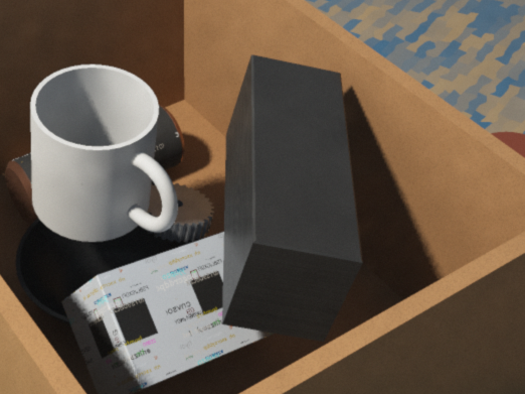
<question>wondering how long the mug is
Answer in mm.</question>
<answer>about 116 millimeters</answer>
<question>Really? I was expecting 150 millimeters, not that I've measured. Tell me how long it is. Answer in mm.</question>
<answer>about 116 millimeters</answer>
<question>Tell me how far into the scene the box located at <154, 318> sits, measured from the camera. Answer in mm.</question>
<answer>about 594 millimeters</answer>
